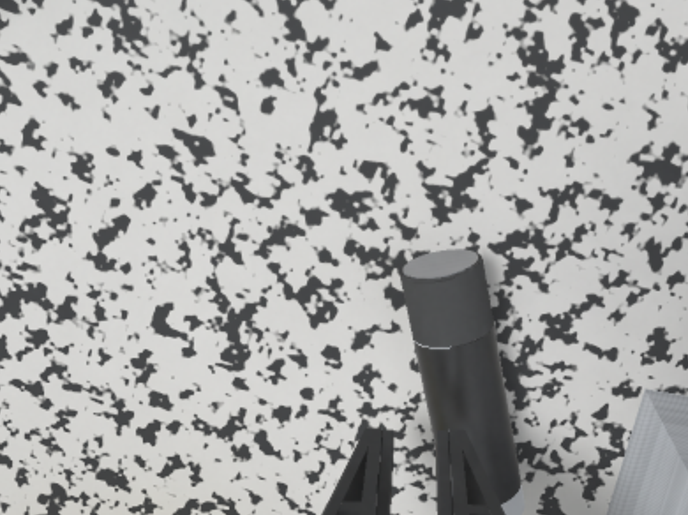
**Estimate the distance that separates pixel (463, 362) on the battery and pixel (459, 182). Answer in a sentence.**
A straight line from pixel (463, 362) on the battery to pixel (459, 182) would be 3.1 cm long.

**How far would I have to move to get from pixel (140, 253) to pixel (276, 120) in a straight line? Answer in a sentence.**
The distance from pixel (140, 253) to pixel (276, 120) is 3.5 cm.

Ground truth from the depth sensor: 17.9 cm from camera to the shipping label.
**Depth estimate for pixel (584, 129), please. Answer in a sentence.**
In camera coordinates, pixel (584, 129) has a depth of 13.9 cm.

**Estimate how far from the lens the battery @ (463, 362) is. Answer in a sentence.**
The range from the camera to the battery @ (463, 362) is 14 cm.

